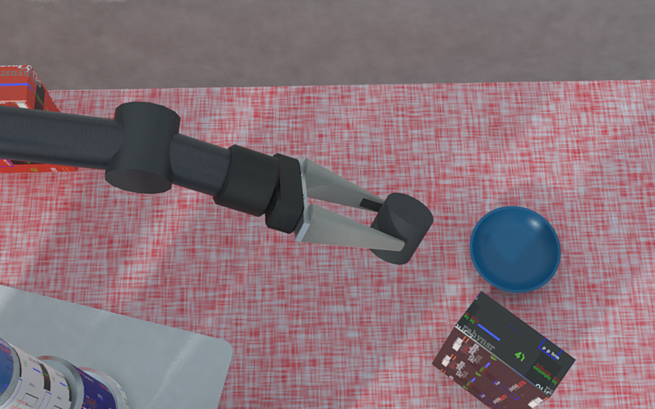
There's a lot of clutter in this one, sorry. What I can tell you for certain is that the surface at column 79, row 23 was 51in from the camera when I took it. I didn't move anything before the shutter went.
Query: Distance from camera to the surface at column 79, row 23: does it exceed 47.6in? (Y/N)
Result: Y
